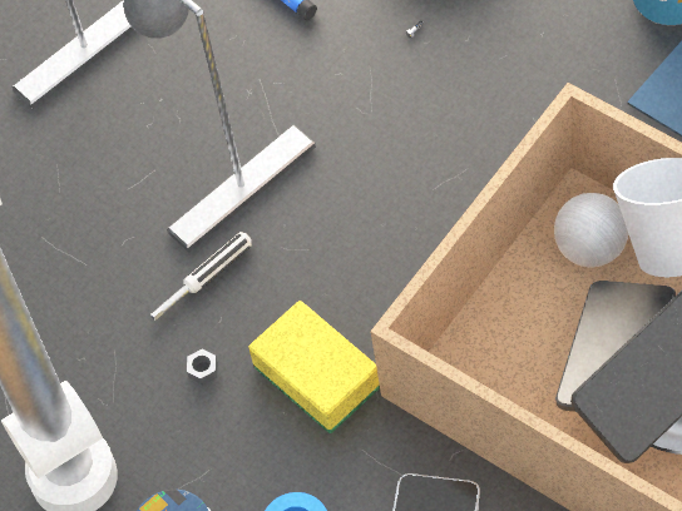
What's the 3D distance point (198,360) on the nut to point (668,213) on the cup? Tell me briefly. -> Approximately 0.44 m.
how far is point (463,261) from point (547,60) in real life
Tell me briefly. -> Around 0.29 m.
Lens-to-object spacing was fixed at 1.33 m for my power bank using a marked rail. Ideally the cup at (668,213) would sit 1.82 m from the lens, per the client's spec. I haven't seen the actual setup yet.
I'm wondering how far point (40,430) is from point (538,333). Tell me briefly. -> Around 0.46 m, point to point.
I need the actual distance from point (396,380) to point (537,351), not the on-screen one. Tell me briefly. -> About 0.14 m.
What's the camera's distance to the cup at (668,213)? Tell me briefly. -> That's 1.86 m.
